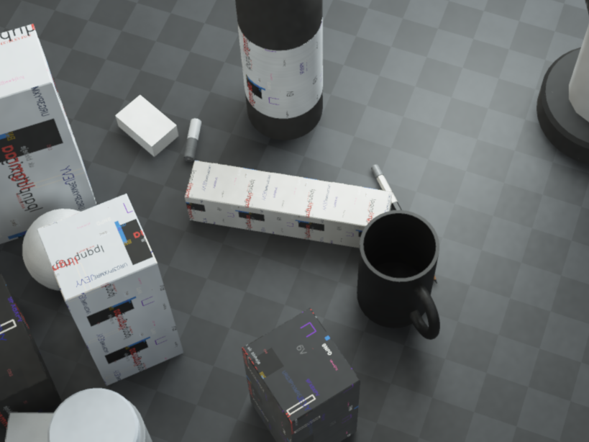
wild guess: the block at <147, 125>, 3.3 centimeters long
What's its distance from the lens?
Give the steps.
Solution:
True size: about 5.6 cm
Endpoints: (125, 107), (168, 143)
Apparent size = sqrt((168 - 125)^2 + (143 - 107)^2) = 56 px
Focal length: about 1170 px
Depth = focal length * true size / apparent size = 1170 * 5.6 / 56 = 117.0 cm
